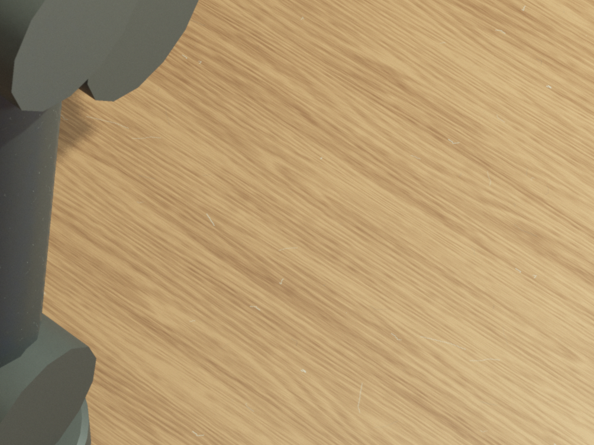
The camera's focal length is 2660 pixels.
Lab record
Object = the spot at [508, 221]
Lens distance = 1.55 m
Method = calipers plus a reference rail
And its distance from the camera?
1.55 m

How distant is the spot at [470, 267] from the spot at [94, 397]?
0.23 m

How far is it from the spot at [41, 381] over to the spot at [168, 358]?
0.16 m

